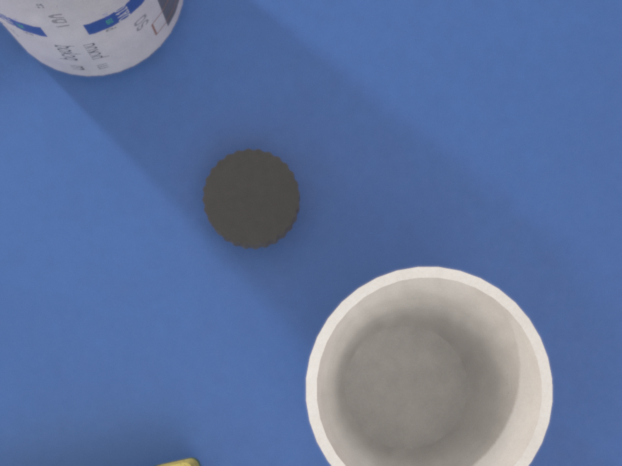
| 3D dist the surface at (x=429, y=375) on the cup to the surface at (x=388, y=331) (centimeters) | 2 |
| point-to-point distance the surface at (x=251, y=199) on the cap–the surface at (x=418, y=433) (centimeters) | 10 |
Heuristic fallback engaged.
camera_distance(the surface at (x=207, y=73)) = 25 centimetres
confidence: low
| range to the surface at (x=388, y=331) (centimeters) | 46 |
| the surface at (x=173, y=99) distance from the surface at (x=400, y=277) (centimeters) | 14 |
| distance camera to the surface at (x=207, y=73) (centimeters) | 47 |
